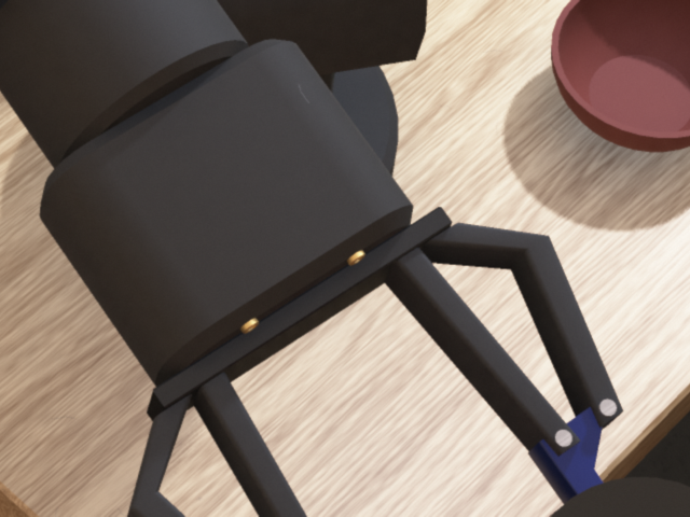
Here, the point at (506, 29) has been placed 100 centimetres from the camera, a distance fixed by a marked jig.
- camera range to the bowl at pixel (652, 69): 98.9 centimetres
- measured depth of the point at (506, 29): 100 centimetres
